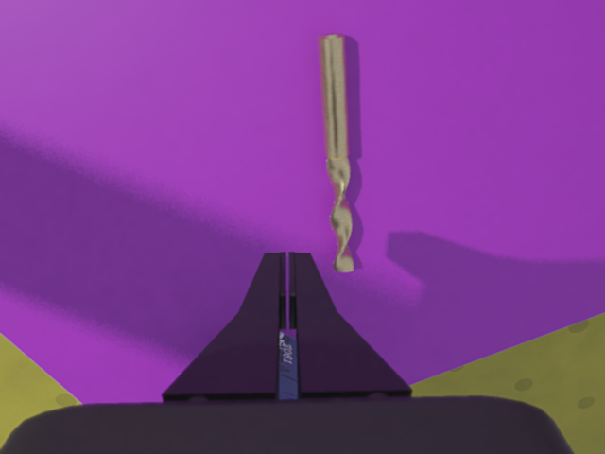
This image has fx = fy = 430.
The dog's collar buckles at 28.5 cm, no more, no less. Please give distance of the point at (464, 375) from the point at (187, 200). Around 22.1 cm
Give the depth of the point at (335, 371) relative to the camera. Around 9.4 cm
